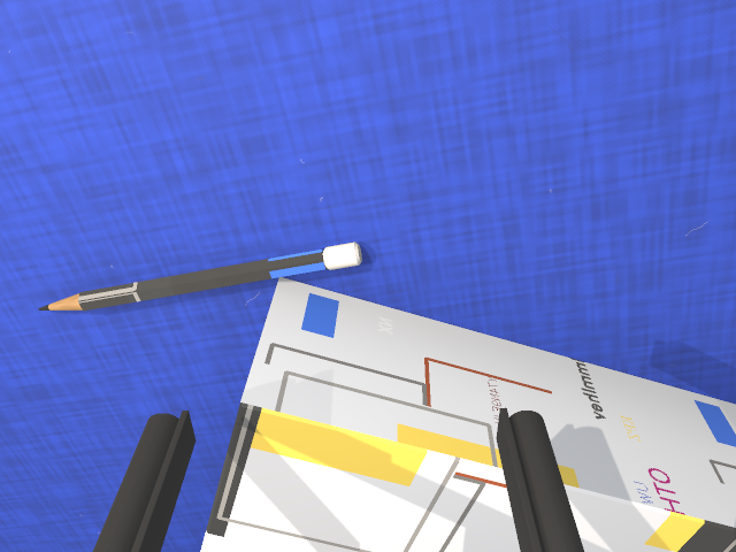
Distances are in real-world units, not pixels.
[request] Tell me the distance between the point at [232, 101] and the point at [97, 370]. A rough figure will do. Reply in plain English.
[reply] About 5 inches, straight-line.
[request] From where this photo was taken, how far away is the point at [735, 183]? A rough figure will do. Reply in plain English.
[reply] It's roughly 8 inches from the lens.
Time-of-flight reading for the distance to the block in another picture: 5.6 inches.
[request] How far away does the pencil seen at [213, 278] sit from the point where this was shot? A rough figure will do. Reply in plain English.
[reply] Roughly 9 inches.
